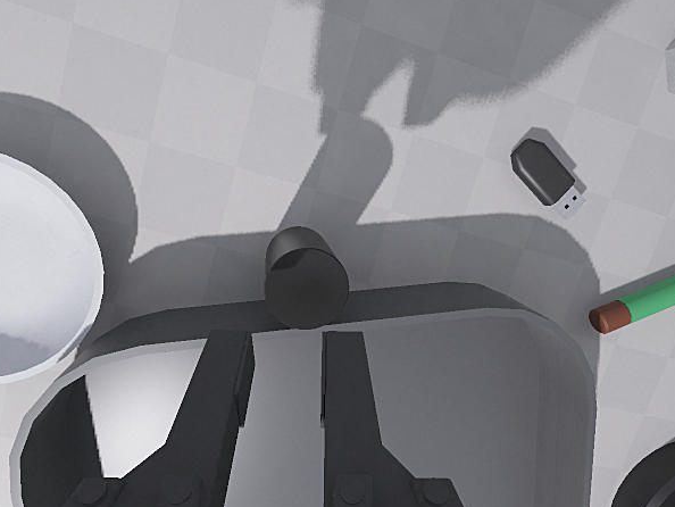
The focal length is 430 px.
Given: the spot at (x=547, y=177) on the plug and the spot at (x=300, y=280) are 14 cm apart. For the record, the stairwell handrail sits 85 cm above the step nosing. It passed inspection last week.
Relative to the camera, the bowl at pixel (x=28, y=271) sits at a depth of 19 cm.
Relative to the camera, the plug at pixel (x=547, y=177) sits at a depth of 21 cm.
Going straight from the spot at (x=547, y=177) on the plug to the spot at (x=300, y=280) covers 14 cm.
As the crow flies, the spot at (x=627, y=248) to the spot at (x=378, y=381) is 16 cm.
